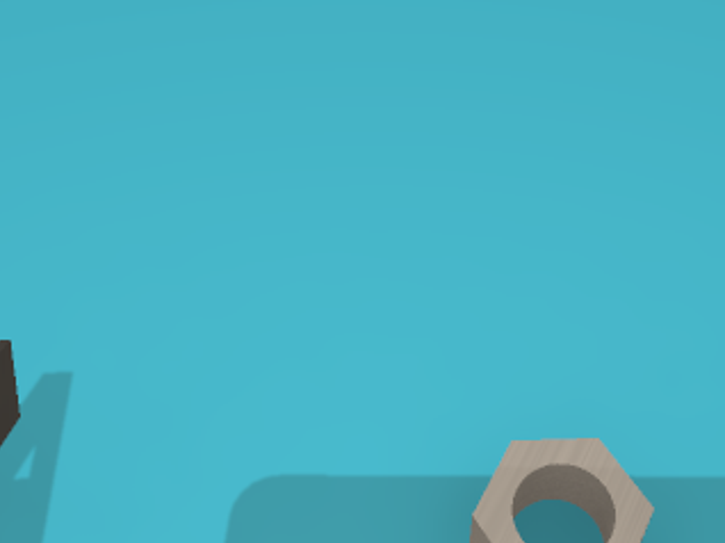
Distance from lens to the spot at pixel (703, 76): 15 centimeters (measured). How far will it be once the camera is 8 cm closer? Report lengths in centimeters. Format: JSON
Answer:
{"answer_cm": 7}
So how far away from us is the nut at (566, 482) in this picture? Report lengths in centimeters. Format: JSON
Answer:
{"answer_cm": 11.2}
